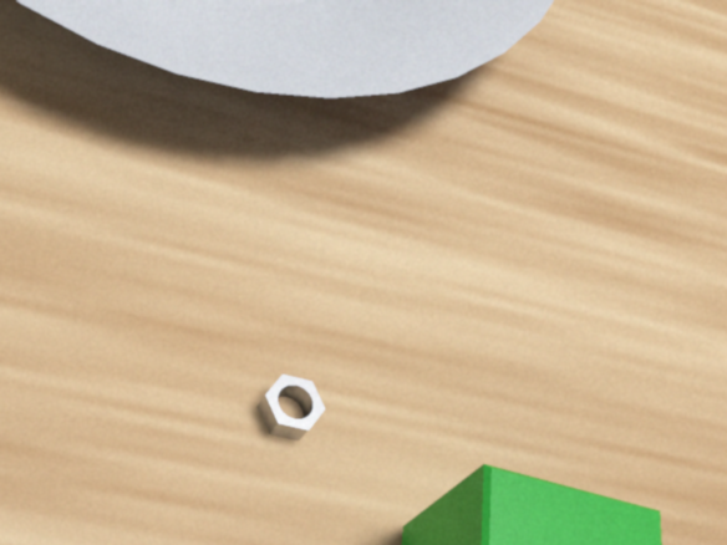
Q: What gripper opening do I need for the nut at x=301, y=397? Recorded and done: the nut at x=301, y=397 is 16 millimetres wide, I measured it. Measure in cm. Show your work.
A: Real size = 1.6 cm (given)
There's nothing to calculate: the width is 1.6 cm.
